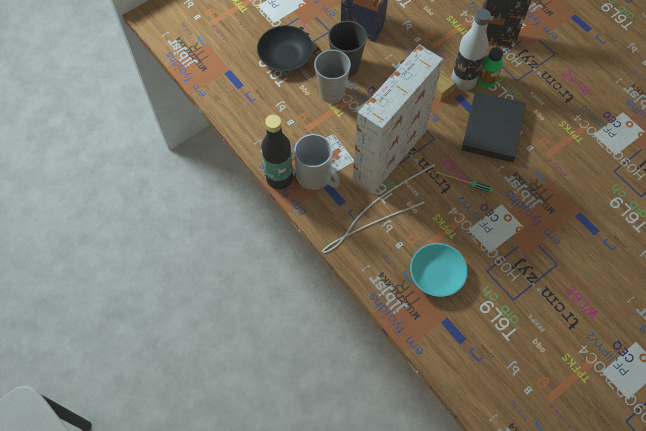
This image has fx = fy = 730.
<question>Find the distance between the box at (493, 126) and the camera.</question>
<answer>The box at (493, 126) sits about 1.64 m away.</answer>
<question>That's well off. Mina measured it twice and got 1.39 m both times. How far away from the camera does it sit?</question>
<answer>Using the given value, 1.39 m.</answer>
